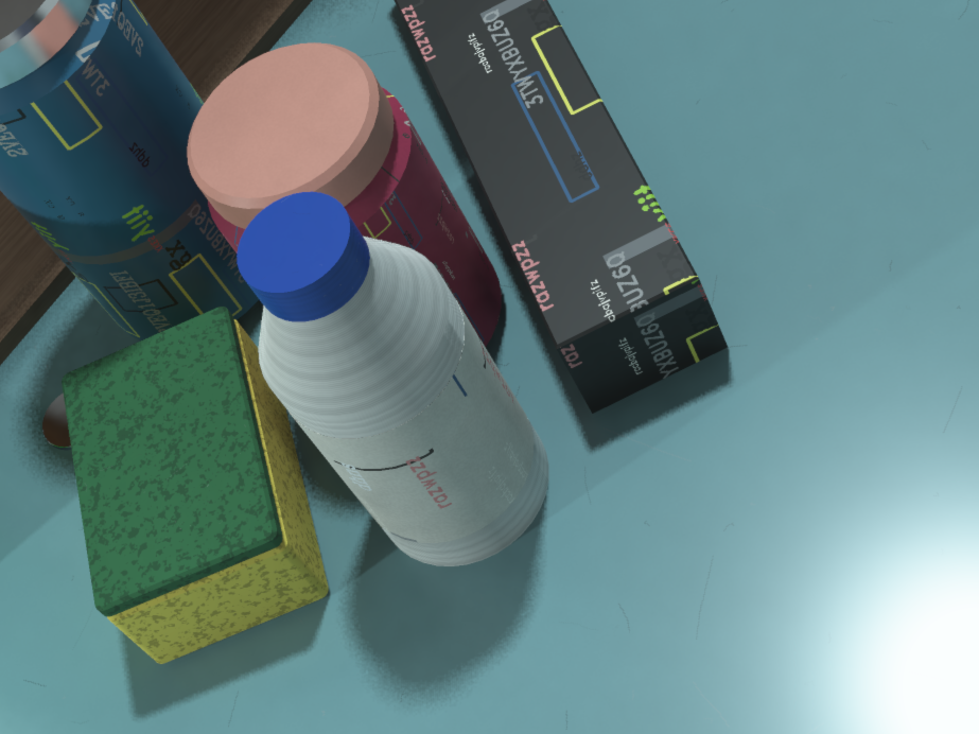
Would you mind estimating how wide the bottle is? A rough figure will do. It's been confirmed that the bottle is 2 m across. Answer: That 2 m doesn't fit this picture. I'd estimate 2 in.
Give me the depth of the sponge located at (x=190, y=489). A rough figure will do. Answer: 22 in
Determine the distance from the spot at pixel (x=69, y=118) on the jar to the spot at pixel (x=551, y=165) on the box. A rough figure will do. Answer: 6 in
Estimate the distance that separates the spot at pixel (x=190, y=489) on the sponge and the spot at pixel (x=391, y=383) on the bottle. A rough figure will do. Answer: 4 in
